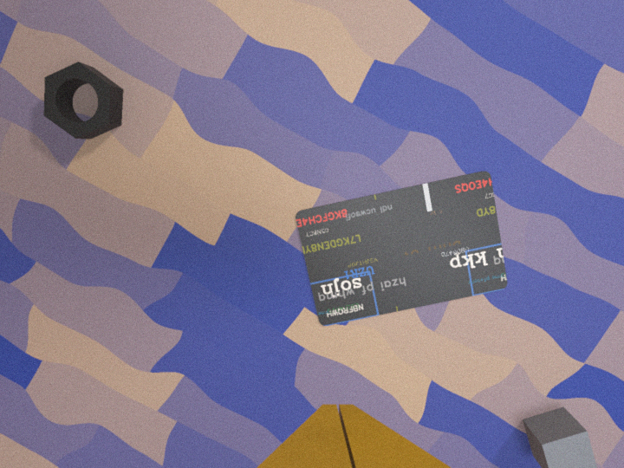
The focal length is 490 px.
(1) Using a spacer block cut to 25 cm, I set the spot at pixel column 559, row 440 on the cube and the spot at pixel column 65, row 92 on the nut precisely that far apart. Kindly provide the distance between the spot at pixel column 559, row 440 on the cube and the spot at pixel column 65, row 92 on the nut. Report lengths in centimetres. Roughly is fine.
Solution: 25 cm
